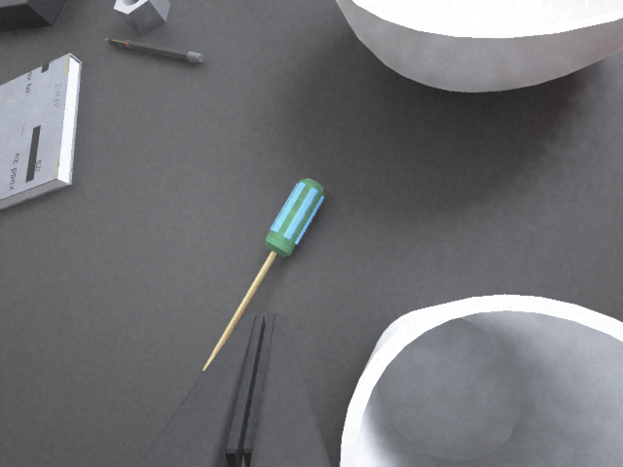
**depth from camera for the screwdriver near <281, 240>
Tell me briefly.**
Close to 15.8 cm.

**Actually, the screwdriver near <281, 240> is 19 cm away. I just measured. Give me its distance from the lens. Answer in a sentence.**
It's 19 cm, as stated.

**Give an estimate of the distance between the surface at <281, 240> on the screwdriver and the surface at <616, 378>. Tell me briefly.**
15.6 cm

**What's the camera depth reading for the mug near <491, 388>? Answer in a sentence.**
That's 15.3 cm.

